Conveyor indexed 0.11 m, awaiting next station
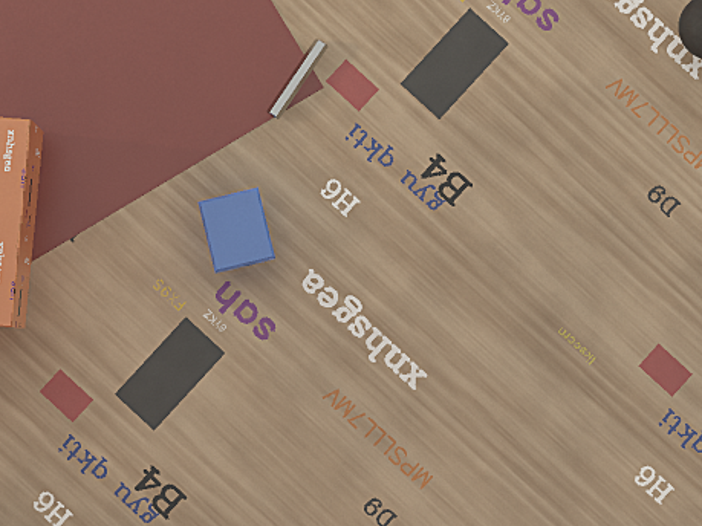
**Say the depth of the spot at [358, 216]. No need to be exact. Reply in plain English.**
It's about 1.3 m away.

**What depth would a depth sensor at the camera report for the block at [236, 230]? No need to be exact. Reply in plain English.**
The camera is 1.3 m from the block at [236, 230].

